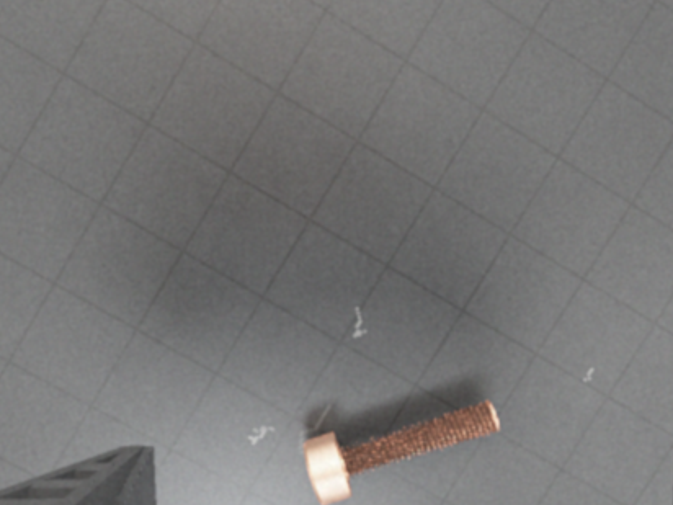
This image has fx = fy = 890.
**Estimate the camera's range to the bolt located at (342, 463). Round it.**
15cm

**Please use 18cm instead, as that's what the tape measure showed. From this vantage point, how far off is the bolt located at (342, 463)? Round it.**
18cm

